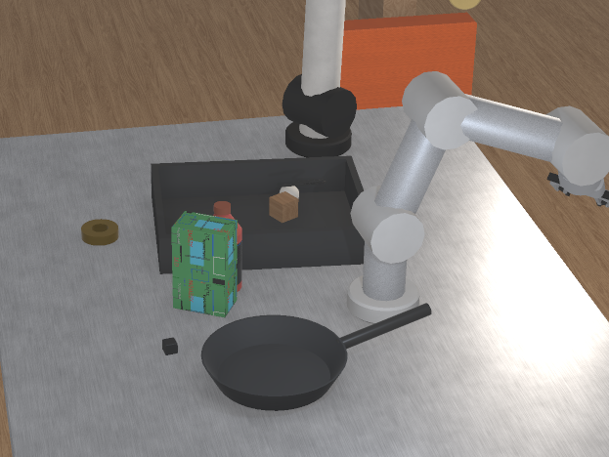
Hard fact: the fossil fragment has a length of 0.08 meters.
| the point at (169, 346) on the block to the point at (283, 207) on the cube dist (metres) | 0.5 |
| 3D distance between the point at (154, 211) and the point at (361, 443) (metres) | 0.75 |
